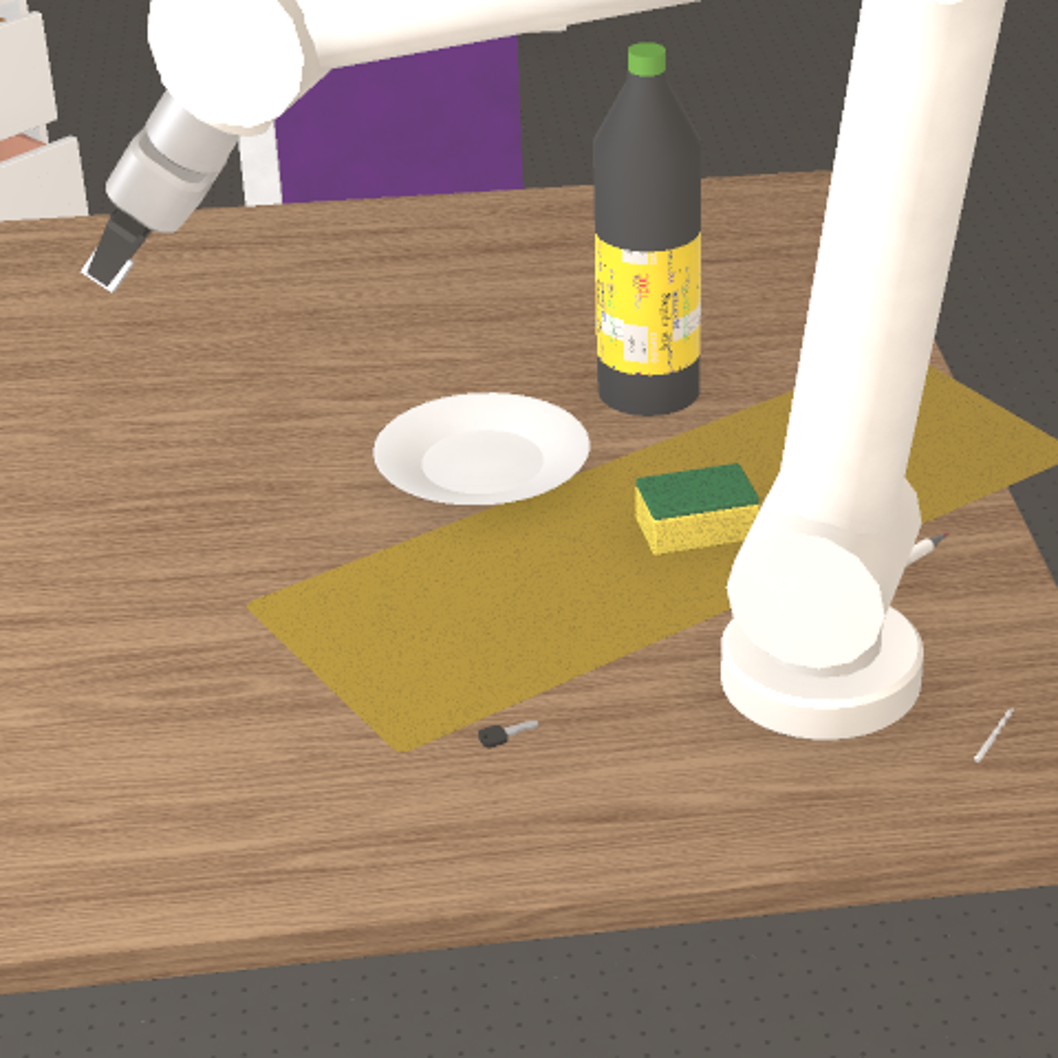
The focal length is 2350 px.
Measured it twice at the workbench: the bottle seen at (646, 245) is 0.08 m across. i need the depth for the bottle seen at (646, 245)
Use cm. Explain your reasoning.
Real size ≈ 8.0 cm (your figure)
Opposite edges: (596, 229), (699, 229)
Size in the image = 699 − 596 = 103 px
Distance = focal length × real size ÷ size in the image = 2350 × 8.0 ÷ 103 = 182.5 cm
